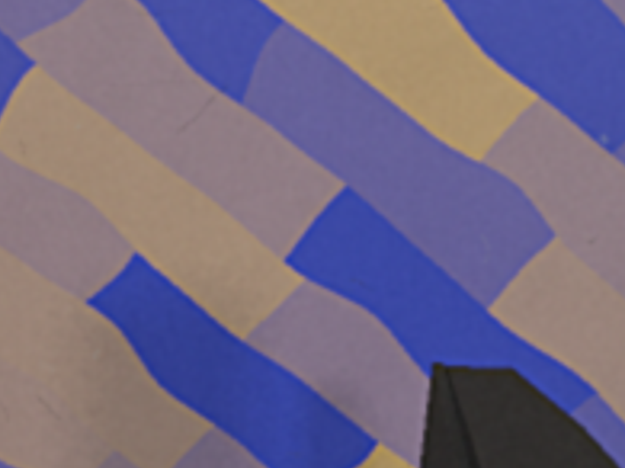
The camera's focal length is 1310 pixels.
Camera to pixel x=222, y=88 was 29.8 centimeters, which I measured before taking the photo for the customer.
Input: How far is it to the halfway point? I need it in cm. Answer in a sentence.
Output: That comes to 14.9 centimeters.
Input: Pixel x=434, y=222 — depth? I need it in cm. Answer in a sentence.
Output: The camera is 30.8 centimeters from pixel x=434, y=222.
